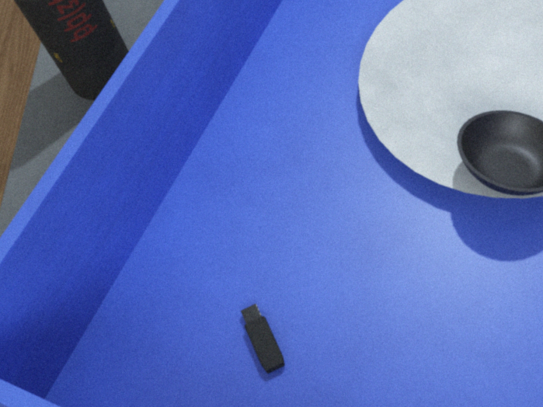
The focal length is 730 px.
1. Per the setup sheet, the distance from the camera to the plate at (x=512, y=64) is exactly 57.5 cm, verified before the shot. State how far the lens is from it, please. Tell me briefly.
It's 57.5 cm away.
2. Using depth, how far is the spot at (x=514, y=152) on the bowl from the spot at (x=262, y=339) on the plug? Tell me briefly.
22.6 cm
